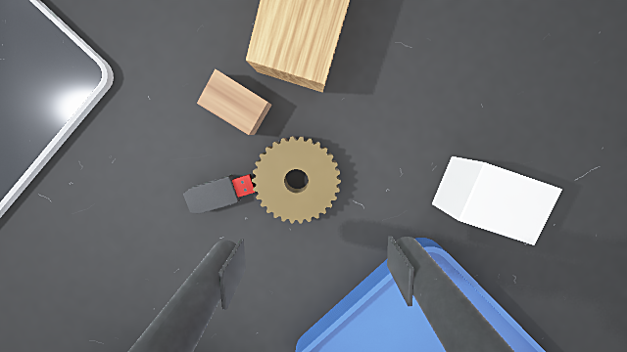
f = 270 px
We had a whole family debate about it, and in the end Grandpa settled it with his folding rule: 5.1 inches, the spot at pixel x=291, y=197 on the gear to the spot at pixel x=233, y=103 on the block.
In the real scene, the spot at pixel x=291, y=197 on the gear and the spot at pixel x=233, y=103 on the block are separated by 5.1 inches, point to point.
